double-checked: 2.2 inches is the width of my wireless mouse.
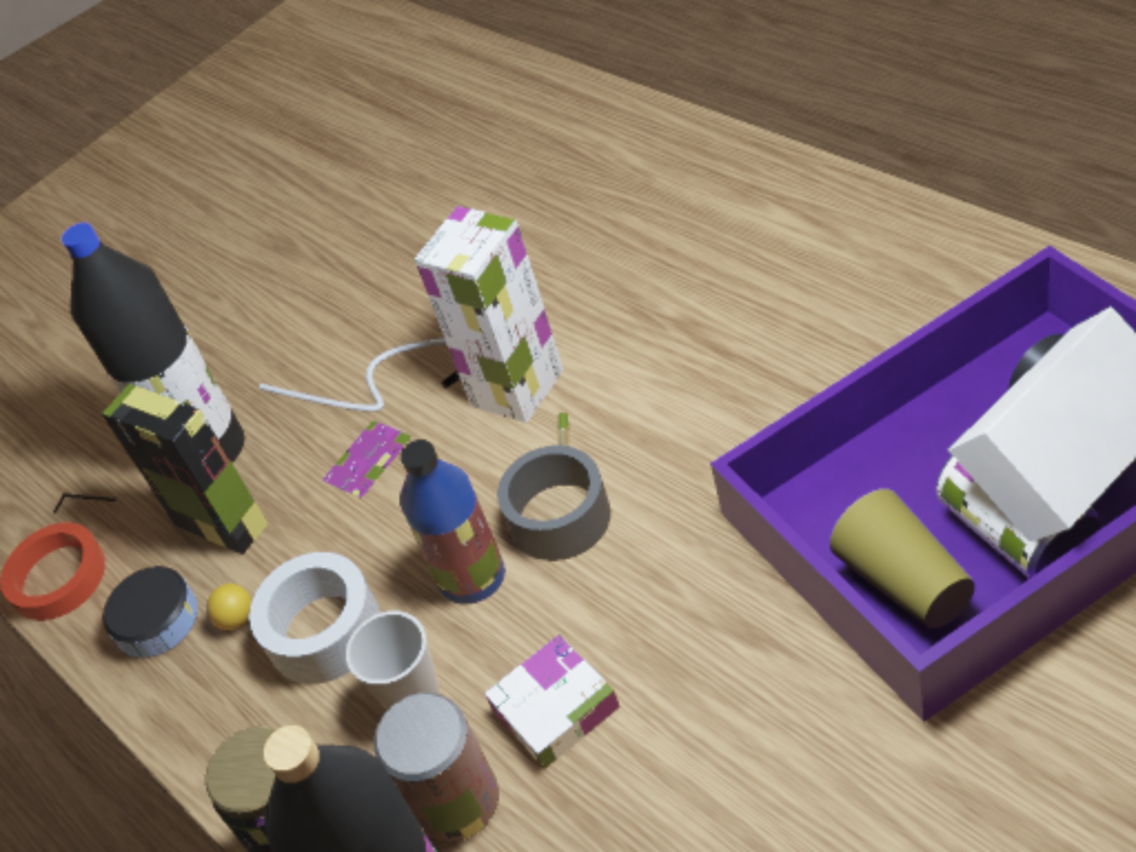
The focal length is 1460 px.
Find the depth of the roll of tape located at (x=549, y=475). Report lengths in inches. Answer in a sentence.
Its depth is about 54.1 inches.
